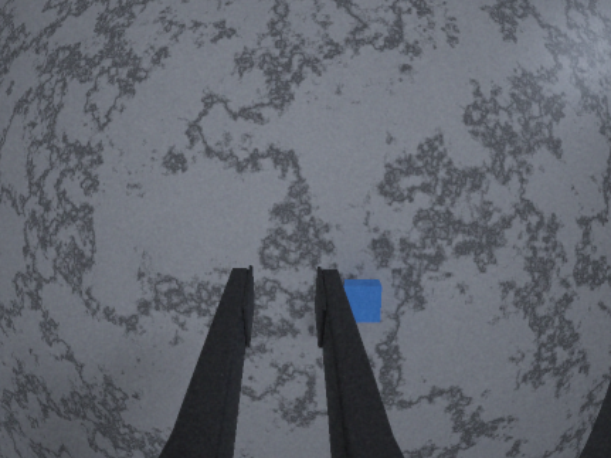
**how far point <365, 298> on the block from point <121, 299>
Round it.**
18 cm

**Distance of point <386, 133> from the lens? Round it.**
20 cm

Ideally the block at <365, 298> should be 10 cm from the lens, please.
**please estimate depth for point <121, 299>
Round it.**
23 cm

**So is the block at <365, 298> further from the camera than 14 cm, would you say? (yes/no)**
Yes

